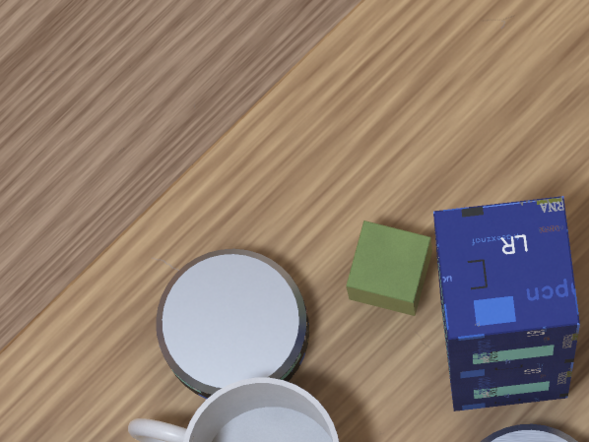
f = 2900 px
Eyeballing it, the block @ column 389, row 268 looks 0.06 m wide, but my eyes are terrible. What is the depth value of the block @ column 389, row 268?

approx. 1.63 m

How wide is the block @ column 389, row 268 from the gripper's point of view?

approx. 0.04 m

